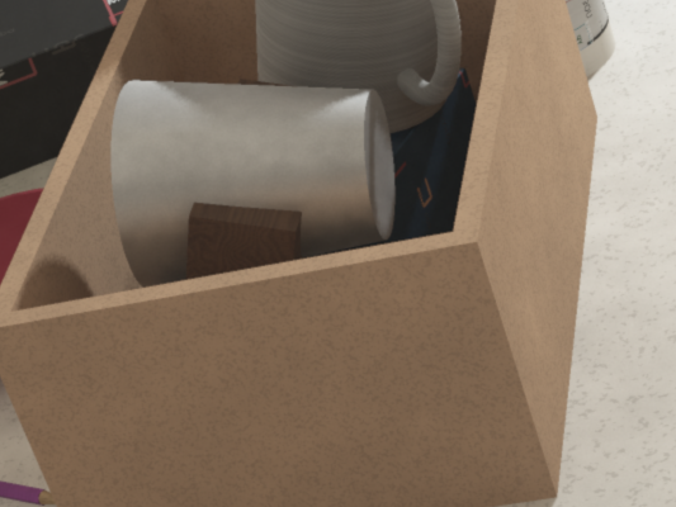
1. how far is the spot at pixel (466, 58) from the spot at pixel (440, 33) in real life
7 inches
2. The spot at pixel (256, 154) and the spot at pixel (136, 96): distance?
2 inches
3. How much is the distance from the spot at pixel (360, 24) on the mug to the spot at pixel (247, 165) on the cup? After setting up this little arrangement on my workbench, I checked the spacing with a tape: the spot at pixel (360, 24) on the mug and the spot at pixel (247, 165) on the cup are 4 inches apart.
4 inches
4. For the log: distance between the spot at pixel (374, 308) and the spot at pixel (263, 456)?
3 inches
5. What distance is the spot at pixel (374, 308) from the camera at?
38 inches
